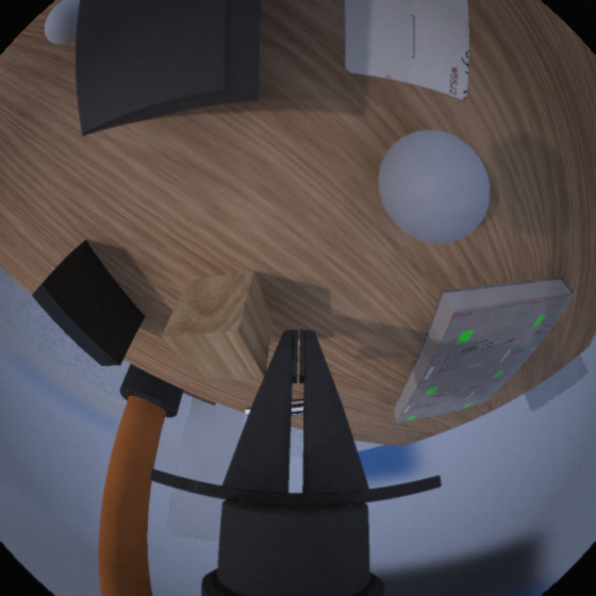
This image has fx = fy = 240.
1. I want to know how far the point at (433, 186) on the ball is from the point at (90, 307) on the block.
18.2 cm.
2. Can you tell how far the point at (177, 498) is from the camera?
123.5 cm.
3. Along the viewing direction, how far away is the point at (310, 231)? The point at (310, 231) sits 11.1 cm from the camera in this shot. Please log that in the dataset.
11.1 cm.
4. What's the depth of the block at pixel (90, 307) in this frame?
11.1 cm.
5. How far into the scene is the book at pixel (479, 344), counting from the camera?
13.9 cm.
